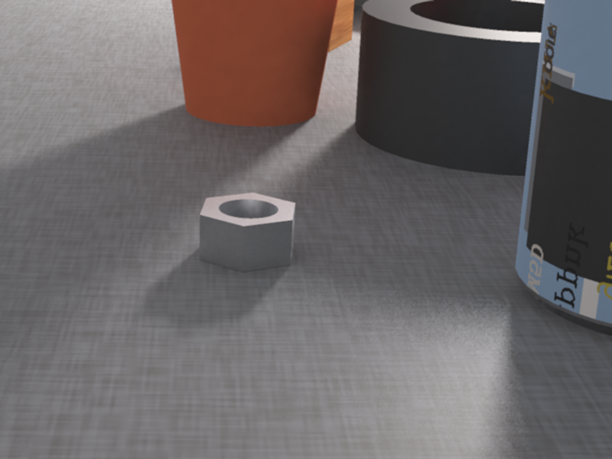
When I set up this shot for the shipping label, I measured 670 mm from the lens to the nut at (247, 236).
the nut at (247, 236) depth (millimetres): 670
